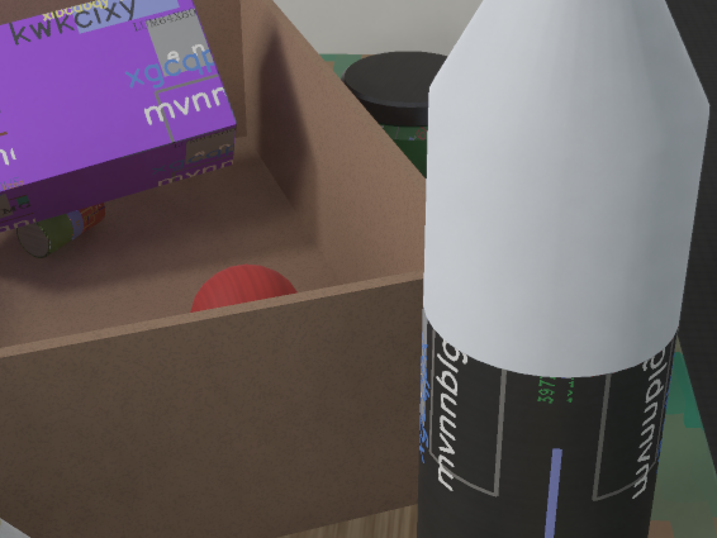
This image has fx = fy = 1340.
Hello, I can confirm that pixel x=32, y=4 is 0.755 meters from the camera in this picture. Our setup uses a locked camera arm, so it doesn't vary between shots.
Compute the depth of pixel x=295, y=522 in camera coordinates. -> 0.53 meters
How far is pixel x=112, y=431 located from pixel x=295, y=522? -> 0.092 meters
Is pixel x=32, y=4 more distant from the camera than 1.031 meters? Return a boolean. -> false
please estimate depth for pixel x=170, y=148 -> 0.668 meters
